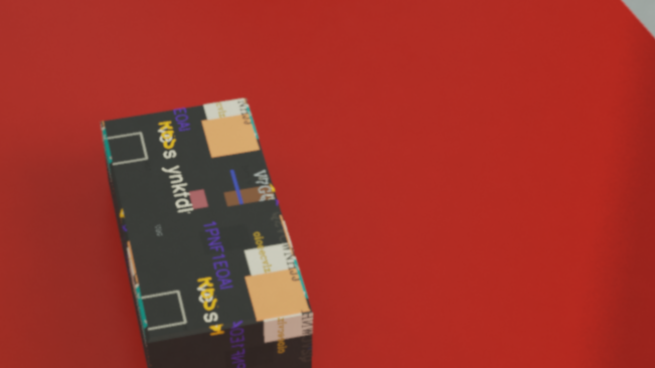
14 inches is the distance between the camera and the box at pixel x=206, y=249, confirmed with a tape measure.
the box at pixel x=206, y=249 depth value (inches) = 14
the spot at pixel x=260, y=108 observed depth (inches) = 16.7
